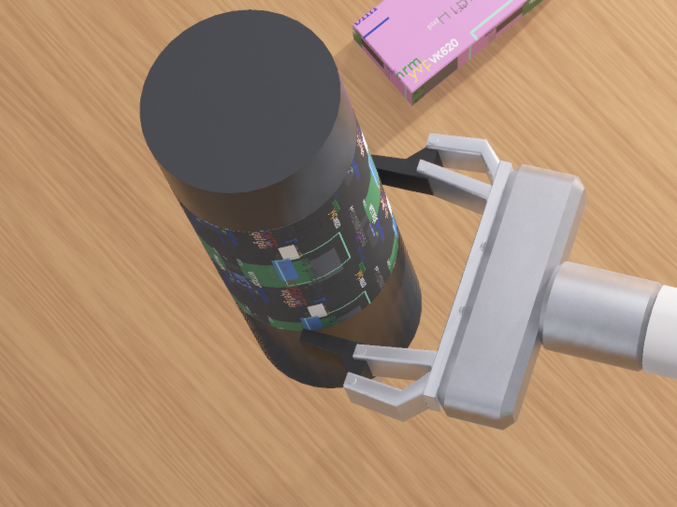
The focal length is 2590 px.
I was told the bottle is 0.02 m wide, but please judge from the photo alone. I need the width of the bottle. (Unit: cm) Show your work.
Distance from the camera ≈ 115.3 cm
Endpoints: (202, 242), (368, 150)
Size in pixels = √((368 − 202)² + (242 − 150)²) = 190 px
Real size = distance from the camera × size in pixels ÷ focal length = 115.3 × 190 ÷ 2590 = 8.5 cm
